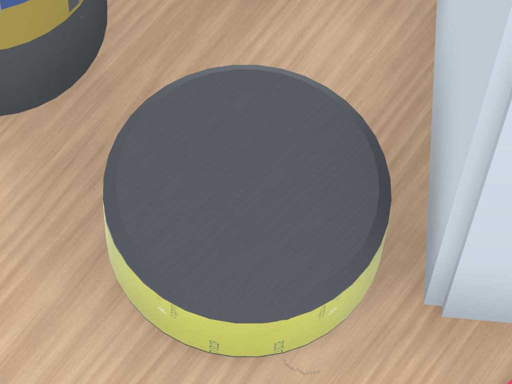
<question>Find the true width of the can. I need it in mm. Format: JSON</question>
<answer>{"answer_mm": 84}</answer>
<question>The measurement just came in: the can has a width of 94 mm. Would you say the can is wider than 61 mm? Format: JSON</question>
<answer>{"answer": true}</answer>
